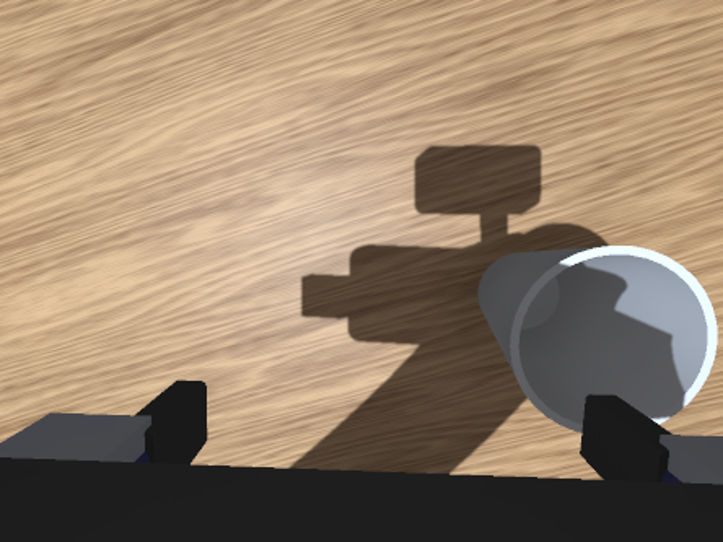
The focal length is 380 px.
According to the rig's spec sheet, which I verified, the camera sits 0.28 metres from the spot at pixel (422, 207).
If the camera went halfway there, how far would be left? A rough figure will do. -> 0.14 metres.
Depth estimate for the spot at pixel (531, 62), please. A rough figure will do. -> Approximately 0.26 metres.
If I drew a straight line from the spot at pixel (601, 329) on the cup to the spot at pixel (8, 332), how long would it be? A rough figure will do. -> Approximately 0.45 metres.
